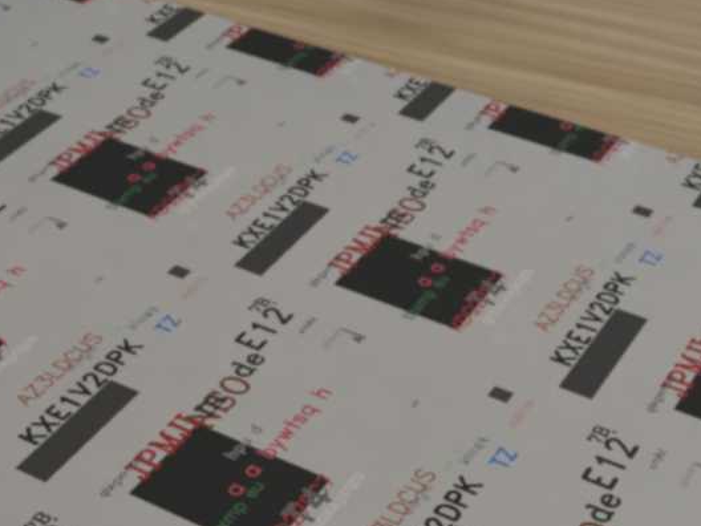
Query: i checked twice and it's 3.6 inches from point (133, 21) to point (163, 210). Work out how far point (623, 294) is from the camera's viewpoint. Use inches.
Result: 14.1 inches.
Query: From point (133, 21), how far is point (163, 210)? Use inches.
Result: 3.6 inches.
